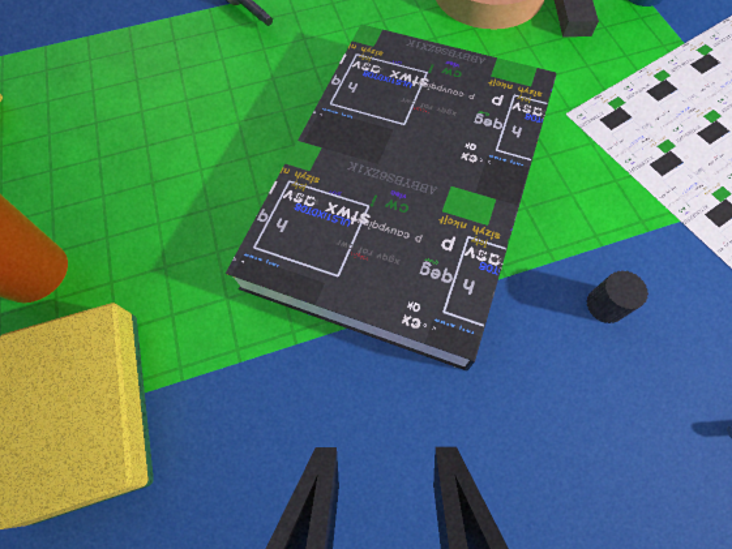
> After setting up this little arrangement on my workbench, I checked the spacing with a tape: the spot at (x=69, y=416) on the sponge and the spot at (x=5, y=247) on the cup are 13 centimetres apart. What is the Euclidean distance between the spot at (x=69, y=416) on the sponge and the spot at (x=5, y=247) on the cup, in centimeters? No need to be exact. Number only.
13
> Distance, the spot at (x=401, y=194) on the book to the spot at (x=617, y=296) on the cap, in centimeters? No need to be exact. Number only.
18
